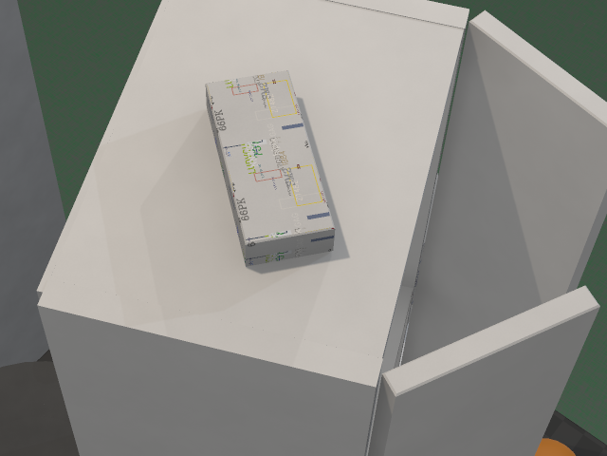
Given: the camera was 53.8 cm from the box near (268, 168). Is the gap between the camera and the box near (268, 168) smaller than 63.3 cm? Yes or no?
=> yes
